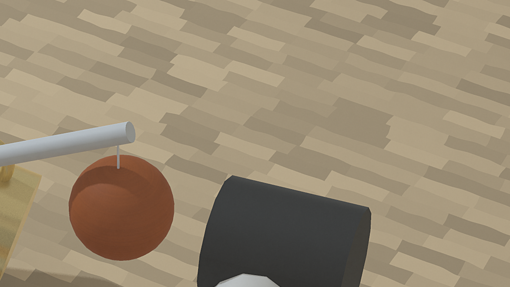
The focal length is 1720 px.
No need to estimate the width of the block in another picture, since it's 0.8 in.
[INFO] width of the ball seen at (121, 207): 2.6 in.
